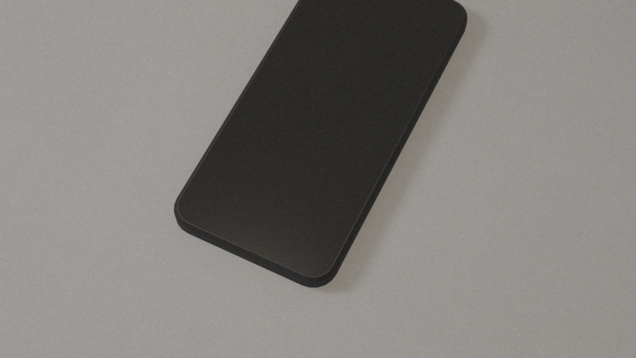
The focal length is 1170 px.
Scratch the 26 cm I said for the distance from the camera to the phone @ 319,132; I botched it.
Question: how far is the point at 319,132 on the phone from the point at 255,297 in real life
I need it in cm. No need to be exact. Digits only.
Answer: 7

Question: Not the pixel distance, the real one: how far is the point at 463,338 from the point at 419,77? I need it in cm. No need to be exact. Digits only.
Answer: 11

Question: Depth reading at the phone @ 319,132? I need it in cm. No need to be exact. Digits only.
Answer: 48

